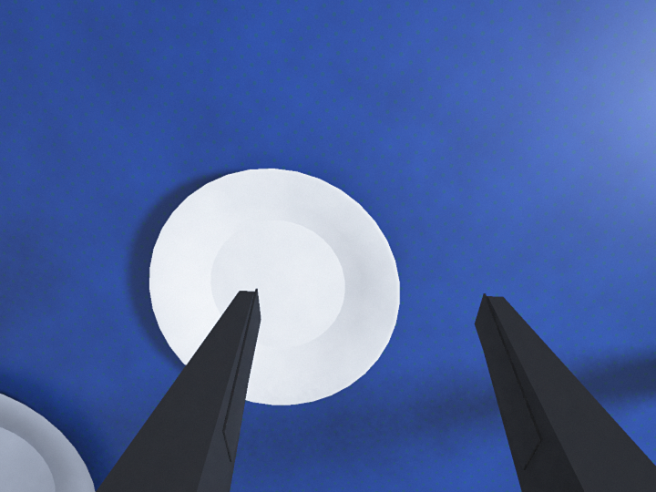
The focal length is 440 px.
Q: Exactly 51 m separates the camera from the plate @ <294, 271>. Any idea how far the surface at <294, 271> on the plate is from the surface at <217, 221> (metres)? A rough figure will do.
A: 0.07 m
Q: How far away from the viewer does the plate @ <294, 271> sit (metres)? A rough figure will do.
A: 51 m can't be right. It looks like about 0.34 m.
